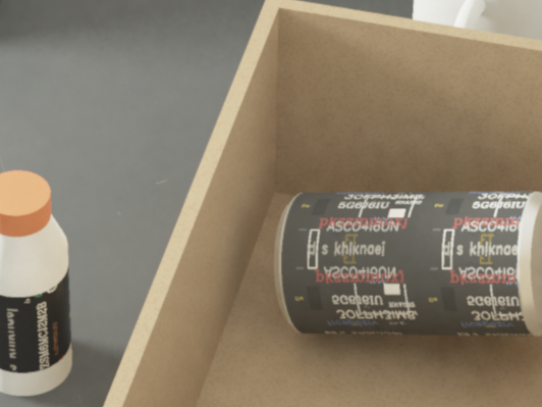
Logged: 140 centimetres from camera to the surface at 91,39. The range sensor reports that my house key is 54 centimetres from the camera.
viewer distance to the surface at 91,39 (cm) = 140
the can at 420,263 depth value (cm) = 120
